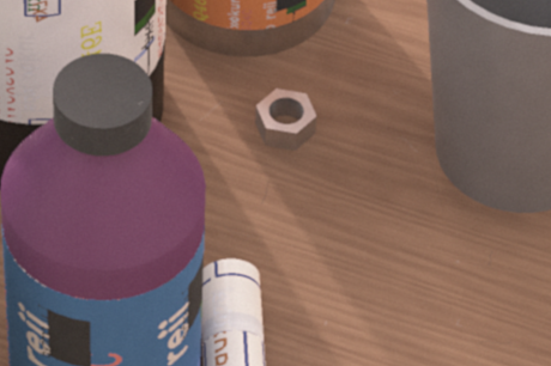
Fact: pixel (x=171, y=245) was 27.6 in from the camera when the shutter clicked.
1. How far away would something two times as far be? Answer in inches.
55.2
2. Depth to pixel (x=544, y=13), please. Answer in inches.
32.3
